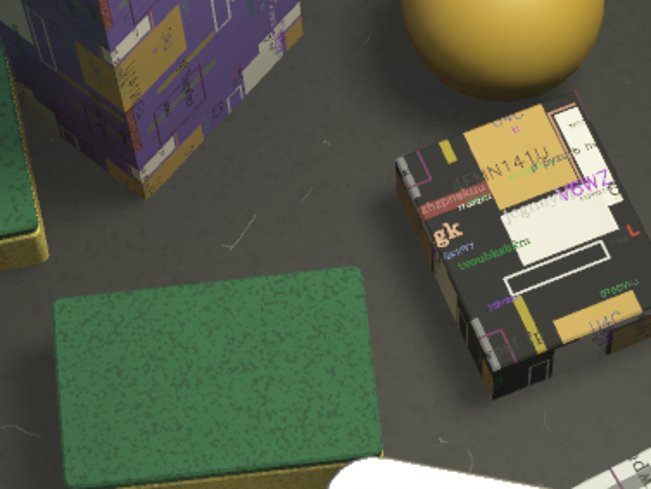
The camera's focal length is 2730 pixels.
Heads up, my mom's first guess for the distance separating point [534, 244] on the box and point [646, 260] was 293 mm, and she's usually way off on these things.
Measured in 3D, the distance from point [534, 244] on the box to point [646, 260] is 39 mm.
